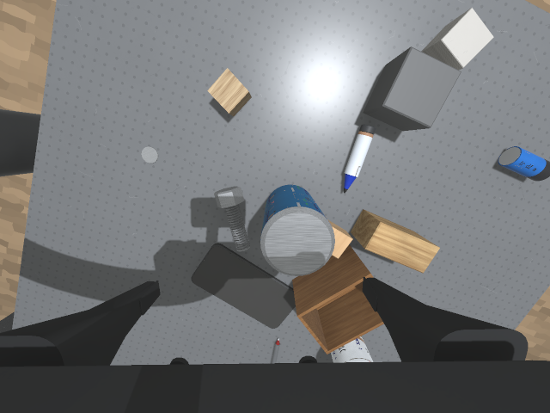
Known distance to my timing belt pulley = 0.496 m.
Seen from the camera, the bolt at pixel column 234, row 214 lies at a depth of 0.299 m.
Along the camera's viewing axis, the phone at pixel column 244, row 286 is 0.343 m out.
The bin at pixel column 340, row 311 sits 0.331 m from the camera.
